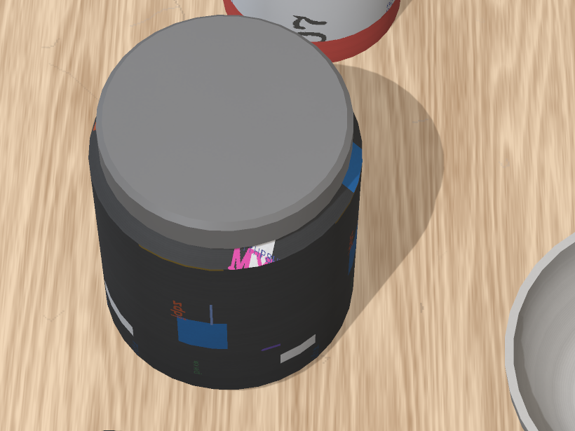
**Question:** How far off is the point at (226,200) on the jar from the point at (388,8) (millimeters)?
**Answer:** That's roughly 179 mm.

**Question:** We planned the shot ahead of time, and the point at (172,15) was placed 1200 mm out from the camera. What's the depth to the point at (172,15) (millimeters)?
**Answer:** That's 1200 mm.

